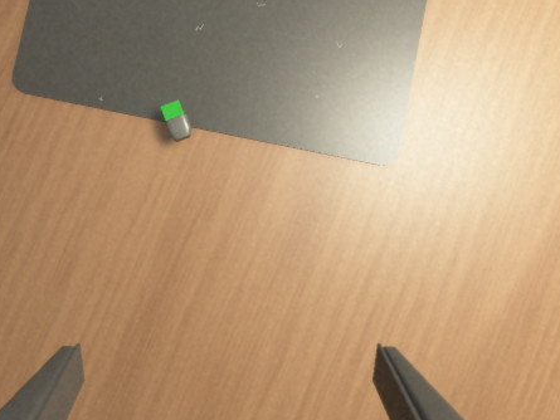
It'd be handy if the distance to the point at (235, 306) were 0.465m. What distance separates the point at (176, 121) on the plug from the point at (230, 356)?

0.211m

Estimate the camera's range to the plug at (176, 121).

0.369m

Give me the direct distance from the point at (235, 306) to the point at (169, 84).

0.207m

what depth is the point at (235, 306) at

0.387m

